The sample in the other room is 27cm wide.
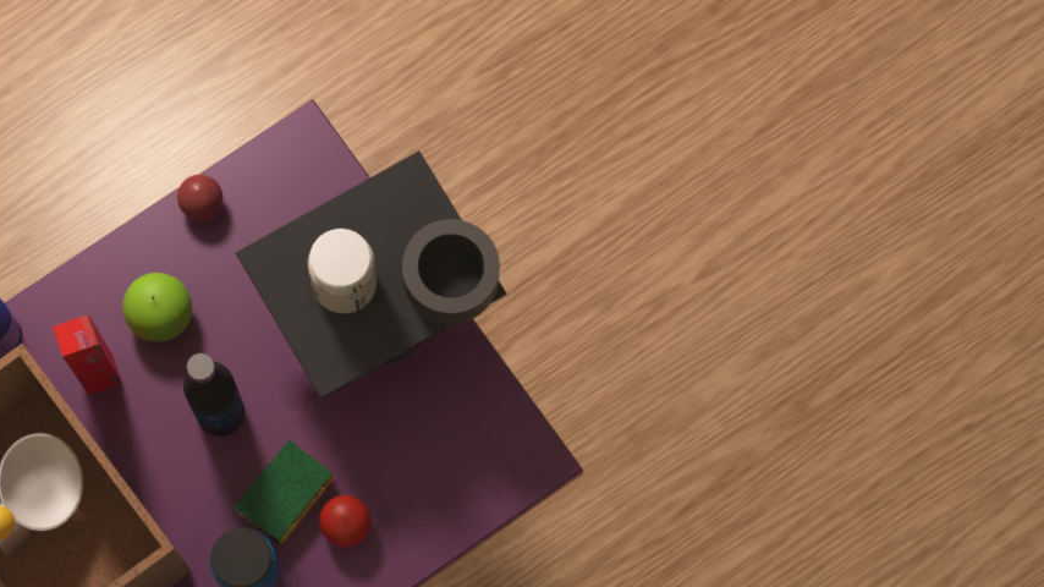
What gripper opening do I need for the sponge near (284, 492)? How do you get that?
Depth: about 259.8 cm
Edges: (260, 473), (307, 510)
Size in the image = sqrt((307 - 260)^2 + (510 - 473)^2) = 60 px
Focal length: about 2170 px
Real size = depth * size in the image / focal length = 259.8 * 60 / 2170 = 7.2 cm
